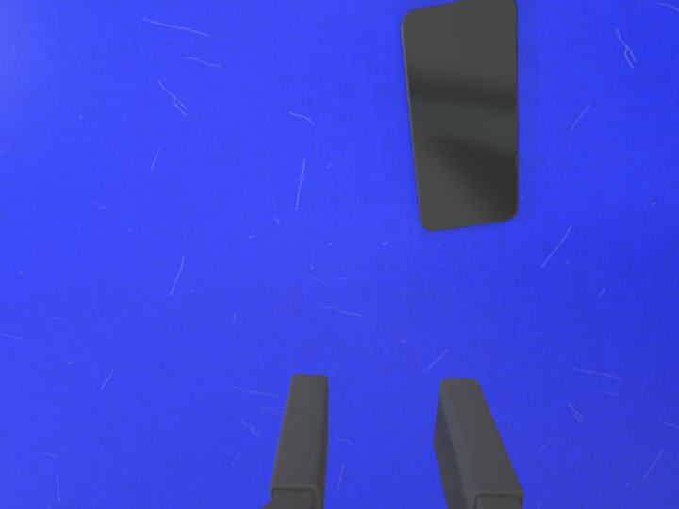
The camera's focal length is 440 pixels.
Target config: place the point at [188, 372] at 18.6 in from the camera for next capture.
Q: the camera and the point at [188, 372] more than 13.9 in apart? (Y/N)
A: Y
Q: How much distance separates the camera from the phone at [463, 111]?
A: ~12.5 in
